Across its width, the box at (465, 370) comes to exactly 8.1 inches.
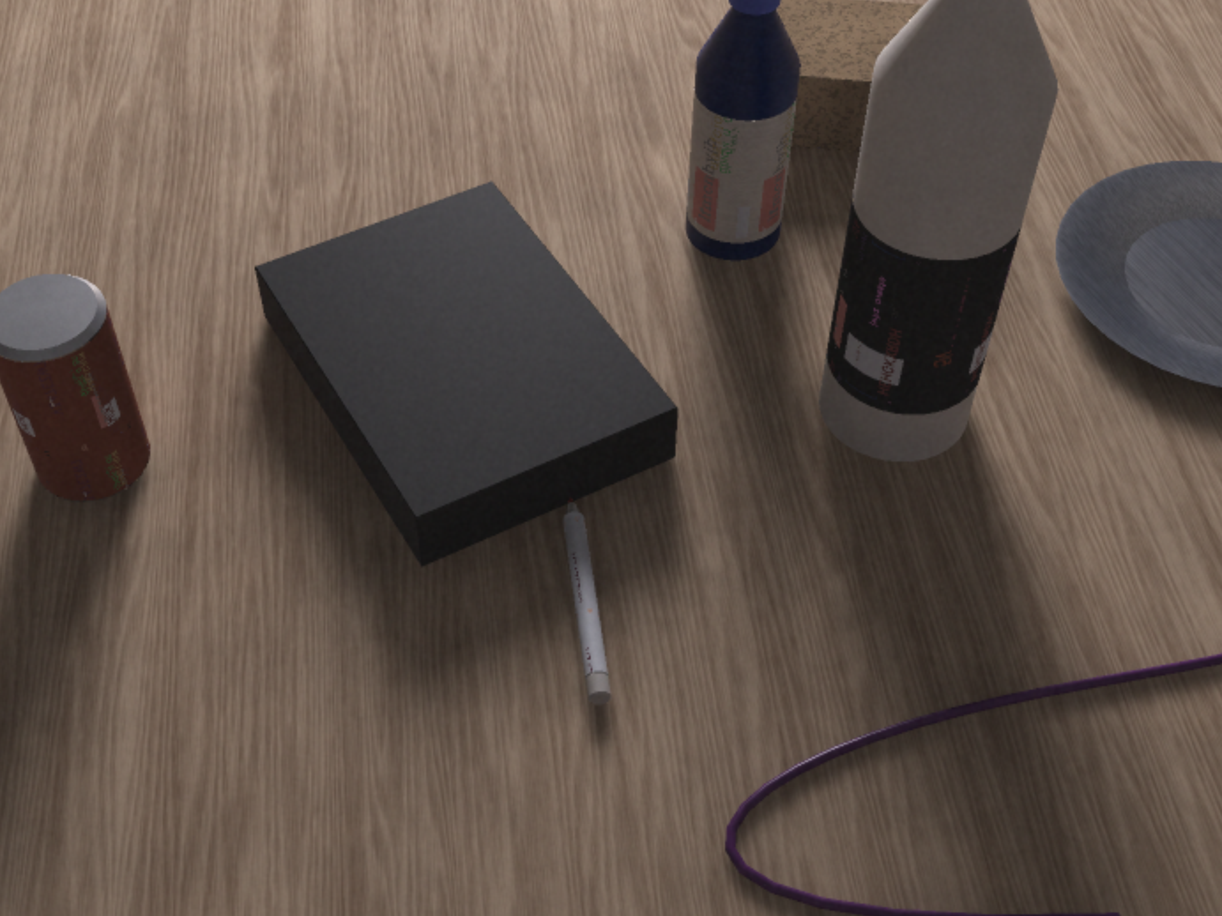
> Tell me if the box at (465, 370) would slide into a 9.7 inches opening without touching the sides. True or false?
true
